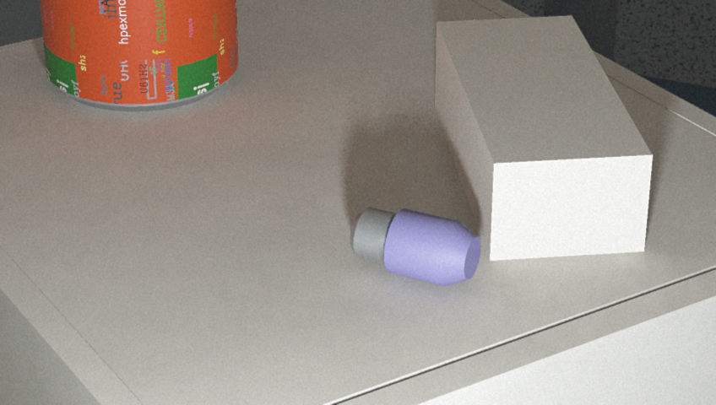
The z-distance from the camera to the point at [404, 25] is 74.1 centimeters.
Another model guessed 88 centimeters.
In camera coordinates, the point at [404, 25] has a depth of 74.1 centimeters.
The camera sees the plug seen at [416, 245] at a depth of 54.9 centimeters.
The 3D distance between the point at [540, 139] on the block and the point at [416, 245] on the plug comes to 5.6 centimeters.
